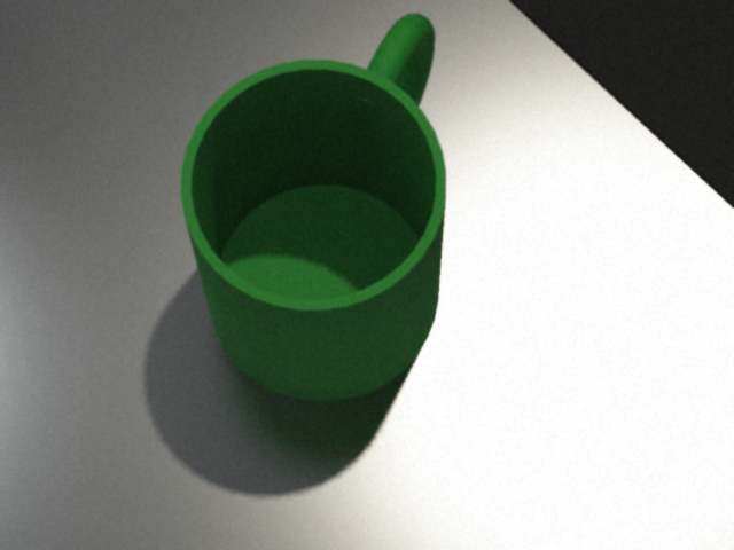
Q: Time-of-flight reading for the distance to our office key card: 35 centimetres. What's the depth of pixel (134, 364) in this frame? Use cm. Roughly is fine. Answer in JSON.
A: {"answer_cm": 73}
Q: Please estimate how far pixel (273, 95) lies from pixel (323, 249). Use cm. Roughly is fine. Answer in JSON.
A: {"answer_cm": 9}
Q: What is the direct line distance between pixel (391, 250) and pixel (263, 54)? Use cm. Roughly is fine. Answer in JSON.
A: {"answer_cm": 8}
